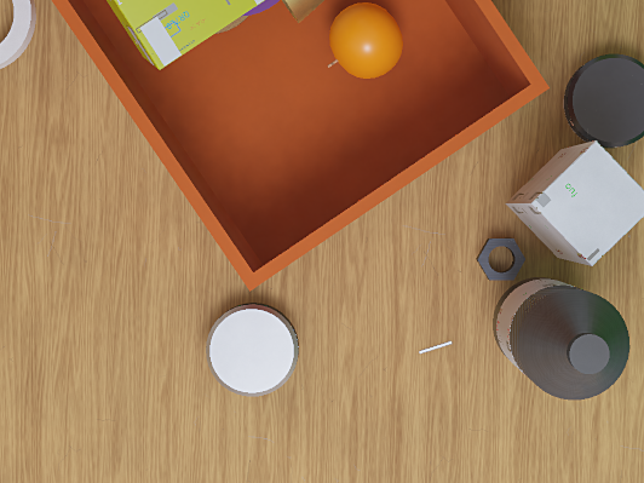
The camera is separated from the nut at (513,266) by 150 centimeters.
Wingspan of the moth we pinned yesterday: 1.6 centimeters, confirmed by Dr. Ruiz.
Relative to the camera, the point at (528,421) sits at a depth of 152 centimeters.
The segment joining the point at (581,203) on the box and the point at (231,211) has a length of 36 centimeters.
